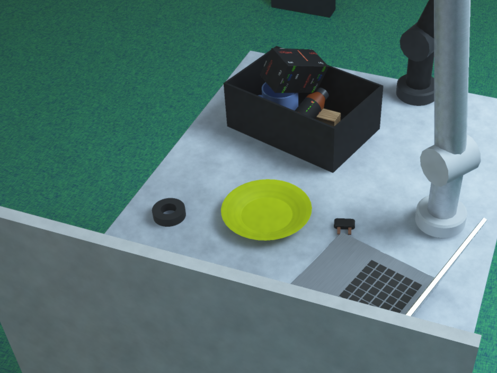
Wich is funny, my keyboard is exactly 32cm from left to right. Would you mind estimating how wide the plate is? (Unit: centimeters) That'd be about 18 cm.
